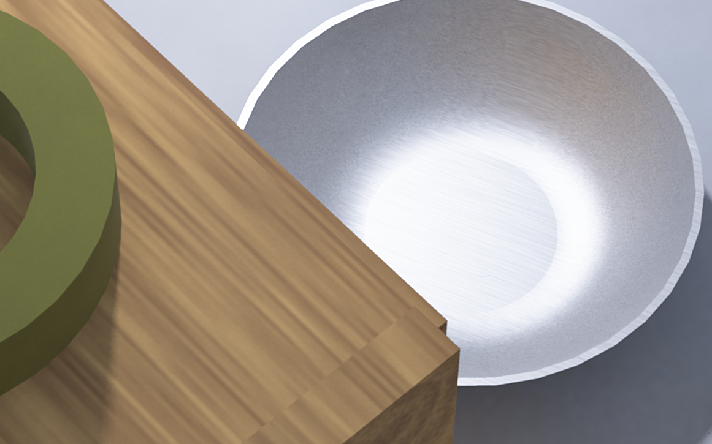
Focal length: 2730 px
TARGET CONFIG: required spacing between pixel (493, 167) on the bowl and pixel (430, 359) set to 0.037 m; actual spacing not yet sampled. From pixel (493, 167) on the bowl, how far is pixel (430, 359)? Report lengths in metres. 0.358 m
